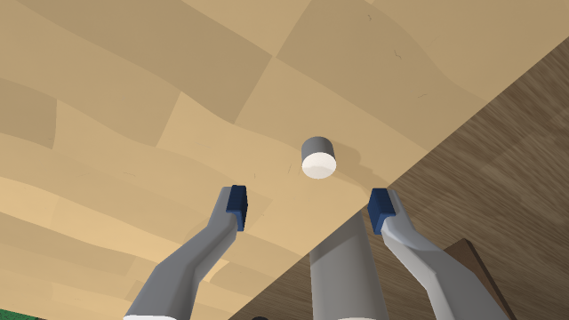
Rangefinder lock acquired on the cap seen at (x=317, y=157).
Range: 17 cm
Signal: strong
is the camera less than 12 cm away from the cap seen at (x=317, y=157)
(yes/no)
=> no
